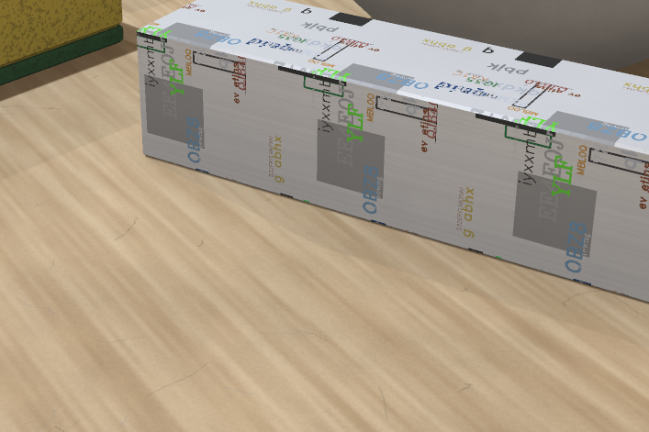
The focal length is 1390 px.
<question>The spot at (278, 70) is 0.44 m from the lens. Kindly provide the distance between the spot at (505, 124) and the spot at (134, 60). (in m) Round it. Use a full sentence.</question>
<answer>Between the spot at (505, 124) and the spot at (134, 60), the distance is 0.21 m.</answer>
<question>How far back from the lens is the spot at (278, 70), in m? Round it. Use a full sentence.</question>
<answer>The distance between the lens and the spot at (278, 70) is 0.44 m.</answer>
